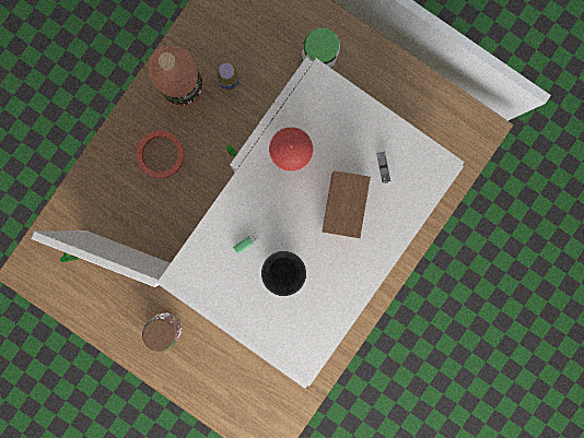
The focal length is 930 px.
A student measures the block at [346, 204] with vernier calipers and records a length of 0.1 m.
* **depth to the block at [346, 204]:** 1.49 m
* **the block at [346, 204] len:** 0.1 m
